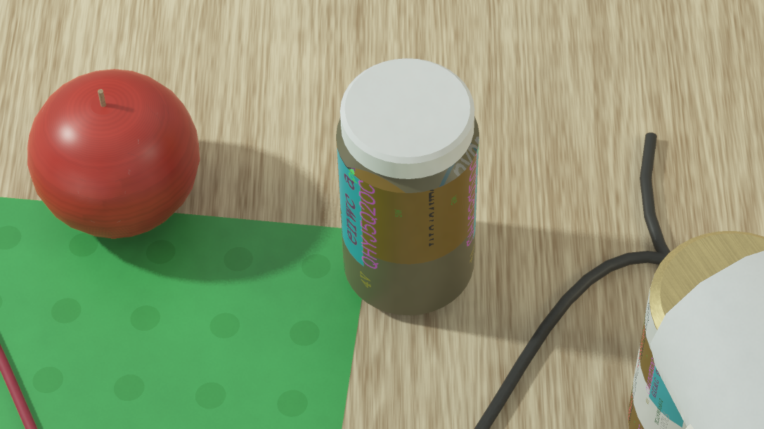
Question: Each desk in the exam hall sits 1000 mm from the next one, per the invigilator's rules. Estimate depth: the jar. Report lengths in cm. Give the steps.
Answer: True span ≈ 6.2 cm
Endpoints: (339, 186), (476, 186)
Span in the image = 476 - 339 = 137 px
Focal length ≈ 1880 px
Distance = focal length × true span / span in the image = 1880 × 6.2 / 137 = 85.1 cm
